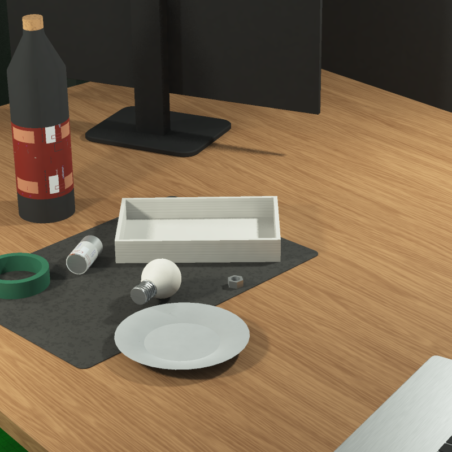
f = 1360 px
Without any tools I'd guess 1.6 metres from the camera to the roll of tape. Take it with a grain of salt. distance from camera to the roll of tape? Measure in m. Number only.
1.8
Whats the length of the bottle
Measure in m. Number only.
0.3
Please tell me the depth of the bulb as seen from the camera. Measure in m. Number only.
1.8
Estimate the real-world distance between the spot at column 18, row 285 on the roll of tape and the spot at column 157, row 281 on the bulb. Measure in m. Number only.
0.2
